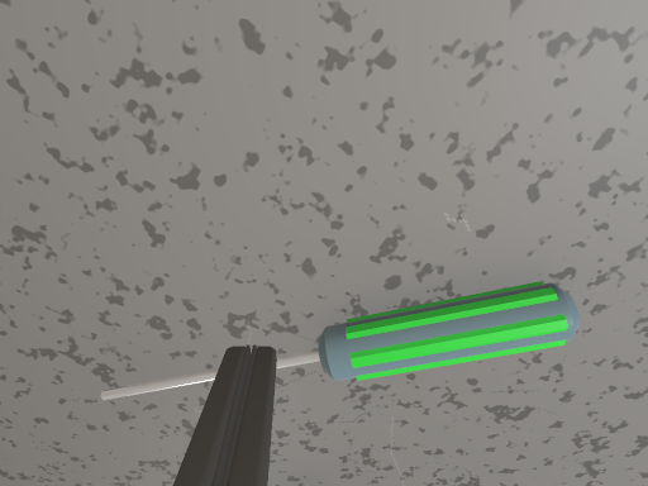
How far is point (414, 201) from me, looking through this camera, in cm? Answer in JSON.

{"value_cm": 11}

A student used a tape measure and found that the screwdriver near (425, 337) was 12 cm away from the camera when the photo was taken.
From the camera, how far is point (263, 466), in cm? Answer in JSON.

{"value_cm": 7.1}

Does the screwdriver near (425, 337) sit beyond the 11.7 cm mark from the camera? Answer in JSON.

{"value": true}

